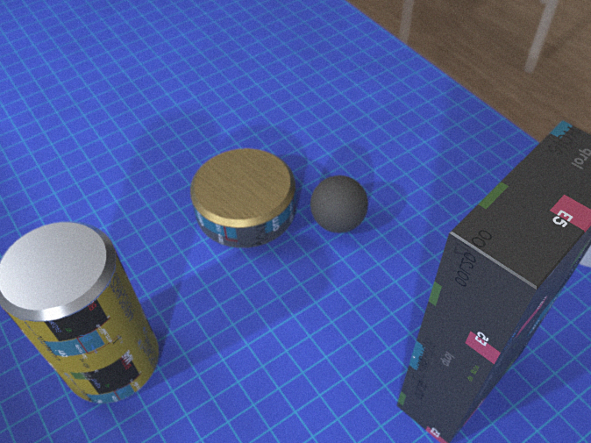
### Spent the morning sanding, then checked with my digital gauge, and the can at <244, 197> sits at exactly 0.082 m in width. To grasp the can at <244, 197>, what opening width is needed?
0.082 m

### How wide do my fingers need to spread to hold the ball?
0.044 m

